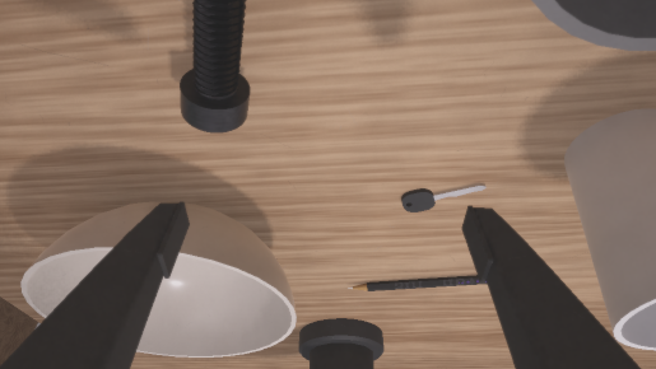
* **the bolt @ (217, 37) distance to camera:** 16.1cm.
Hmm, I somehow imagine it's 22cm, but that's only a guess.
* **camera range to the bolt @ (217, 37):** 16.1cm.
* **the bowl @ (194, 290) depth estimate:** 34.6cm.
